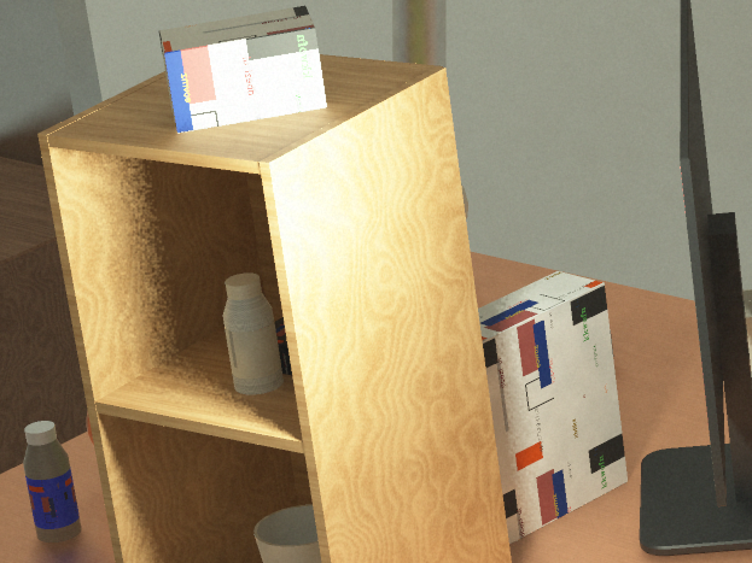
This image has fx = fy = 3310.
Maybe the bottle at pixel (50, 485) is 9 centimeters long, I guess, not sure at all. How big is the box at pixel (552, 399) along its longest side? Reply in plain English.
Approximately 22 centimeters.
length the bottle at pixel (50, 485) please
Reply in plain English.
It's about 12 centimeters long.
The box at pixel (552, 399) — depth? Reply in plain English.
It's roughly 311 centimeters from the lens.
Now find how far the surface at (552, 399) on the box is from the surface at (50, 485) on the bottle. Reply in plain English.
Looks like 51 centimeters.
